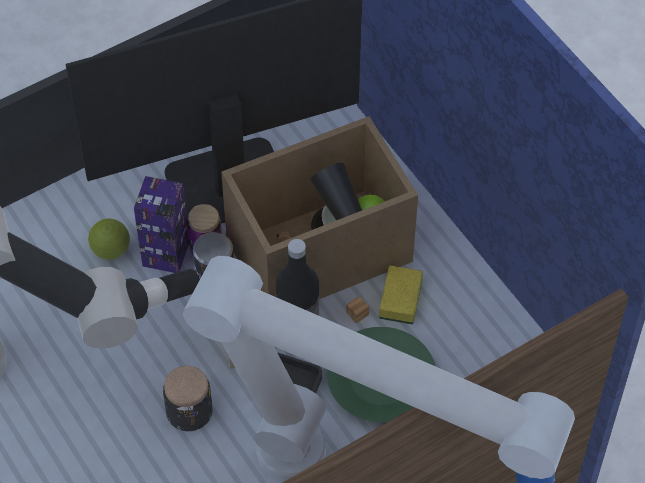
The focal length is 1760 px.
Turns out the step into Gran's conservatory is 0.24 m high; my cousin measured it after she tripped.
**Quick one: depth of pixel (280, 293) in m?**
3.1 m

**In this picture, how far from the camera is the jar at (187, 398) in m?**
3.08 m

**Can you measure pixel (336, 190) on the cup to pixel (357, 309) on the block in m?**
0.23 m

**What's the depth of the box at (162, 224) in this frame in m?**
3.21 m

